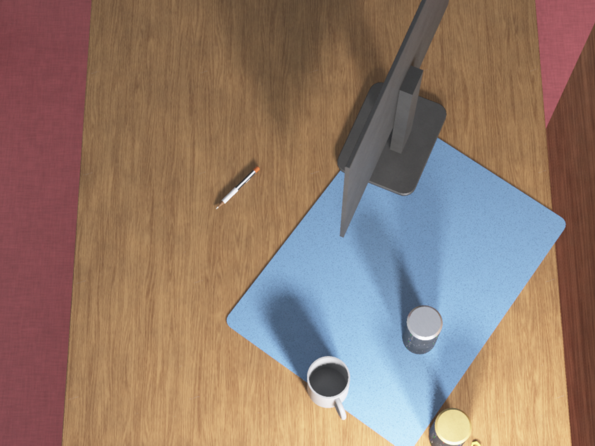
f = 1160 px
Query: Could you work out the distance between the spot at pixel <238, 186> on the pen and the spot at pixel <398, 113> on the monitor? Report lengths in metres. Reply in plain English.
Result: Somewhere around 0.37m.
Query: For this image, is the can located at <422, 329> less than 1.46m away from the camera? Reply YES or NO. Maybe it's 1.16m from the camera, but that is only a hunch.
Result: NO.
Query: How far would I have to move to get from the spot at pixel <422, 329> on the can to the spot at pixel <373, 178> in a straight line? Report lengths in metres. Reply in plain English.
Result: Estimated: 0.37m.
